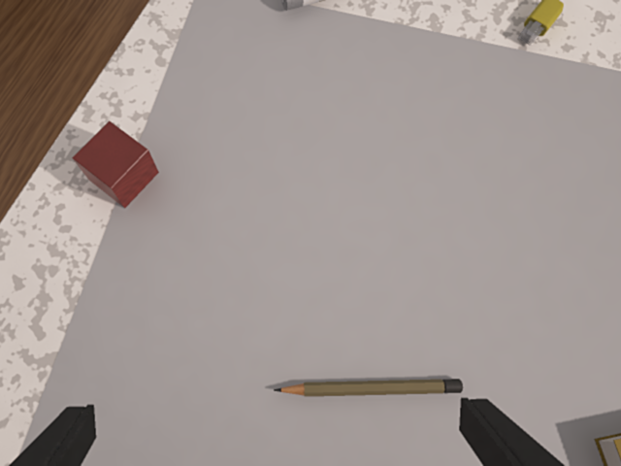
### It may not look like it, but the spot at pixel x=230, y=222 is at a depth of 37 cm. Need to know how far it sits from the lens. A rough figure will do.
37 cm

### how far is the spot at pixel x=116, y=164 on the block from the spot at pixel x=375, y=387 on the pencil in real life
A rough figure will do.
about 22 cm

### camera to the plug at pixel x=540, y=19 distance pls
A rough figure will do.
about 43 cm

